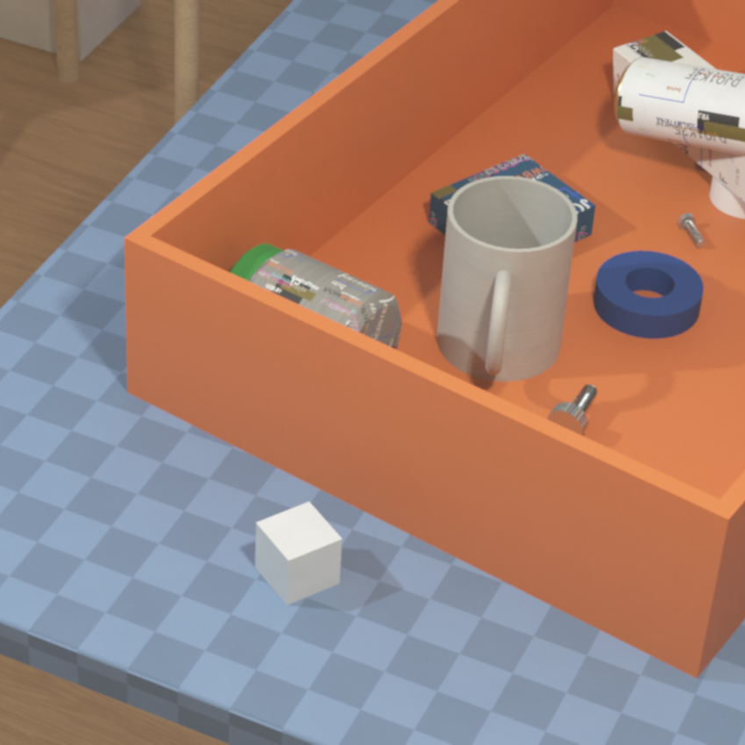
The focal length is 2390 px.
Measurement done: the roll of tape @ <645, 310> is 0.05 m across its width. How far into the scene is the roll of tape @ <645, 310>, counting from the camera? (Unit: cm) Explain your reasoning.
Real span = 5.0 cm, as given
Opposite edges: (595, 287), (701, 302)
Apparent span = √((701 − 595)² + (302 − 287)²) = 107 px
Distance = focal length × real span ÷ apparent span = 2390 × 5.0 ÷ 107 = 111.7 cm
